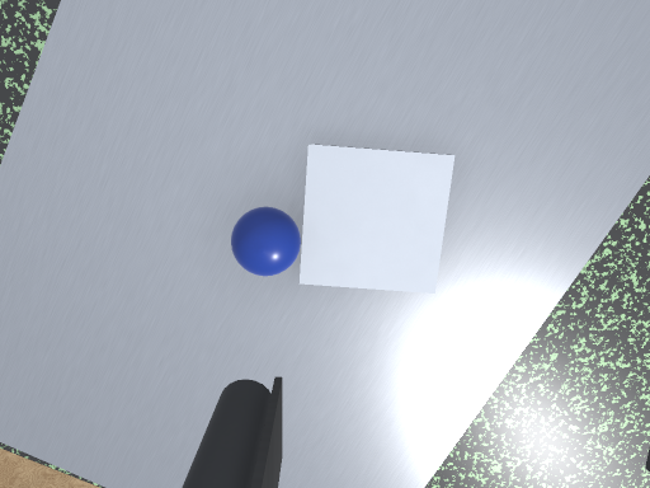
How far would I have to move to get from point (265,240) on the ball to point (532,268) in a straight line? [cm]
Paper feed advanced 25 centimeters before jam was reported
16.9
